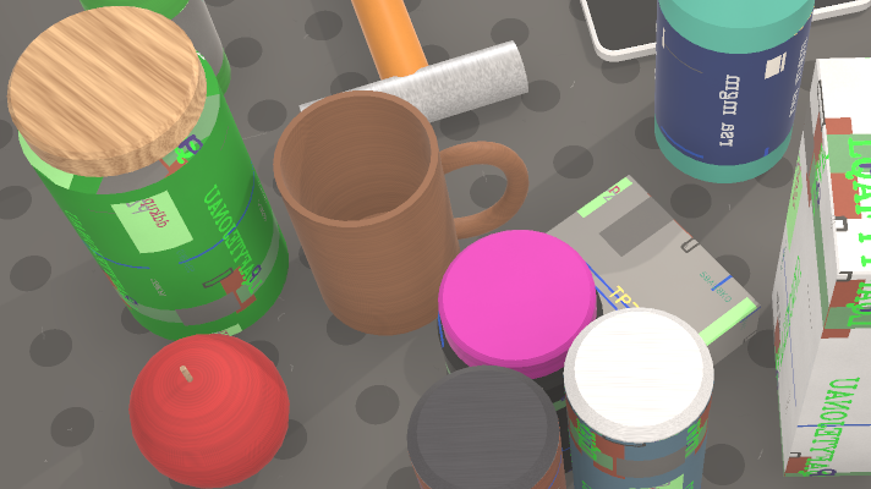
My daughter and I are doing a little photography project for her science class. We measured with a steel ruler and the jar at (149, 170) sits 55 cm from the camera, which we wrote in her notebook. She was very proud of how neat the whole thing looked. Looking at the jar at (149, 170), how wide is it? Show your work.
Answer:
Distance = 55.0 cm, as given
Endpoints: (74, 226), (234, 120)
Size in pixels = sqrt((234 - 74)^2 + (226 - 120)^2) = 192 px
Focal length ≈ 1380 px
Real size = distance * size in pixels / focal length = 55.0 * 192 / 1380 = 7.7 cm
